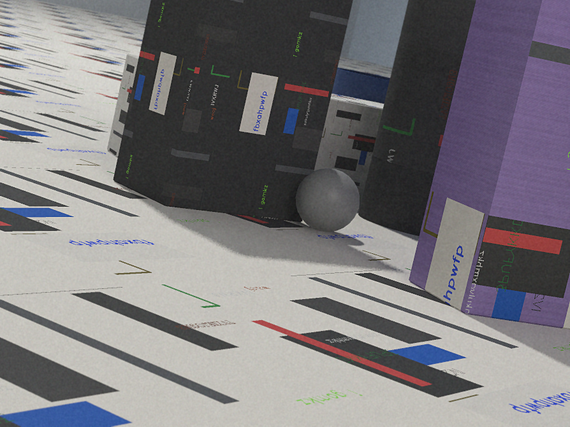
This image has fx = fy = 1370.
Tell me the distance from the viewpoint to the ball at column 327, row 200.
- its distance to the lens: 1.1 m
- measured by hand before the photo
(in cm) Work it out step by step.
Distance ≈ 110.0 cm, as given
So the depth is 110.0 cm.
